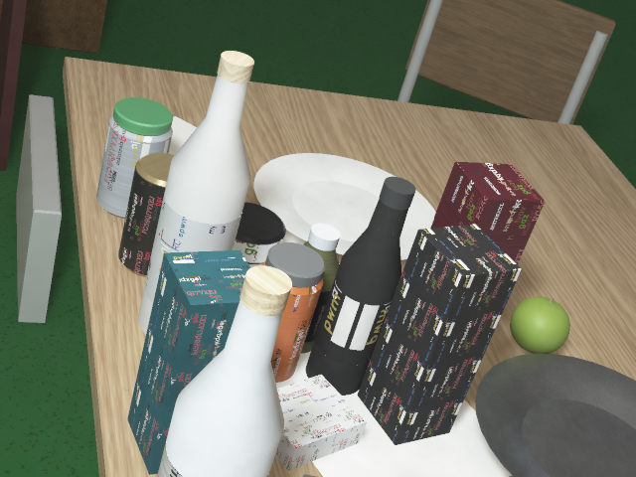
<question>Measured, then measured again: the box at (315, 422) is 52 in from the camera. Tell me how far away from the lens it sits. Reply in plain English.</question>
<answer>The depth is 52 in.</answer>
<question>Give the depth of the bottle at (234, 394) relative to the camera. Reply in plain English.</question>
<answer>36.7 in from the camera.</answer>
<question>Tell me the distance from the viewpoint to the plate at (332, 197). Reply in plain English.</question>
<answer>The camera is 73.7 in from the plate at (332, 197).</answer>
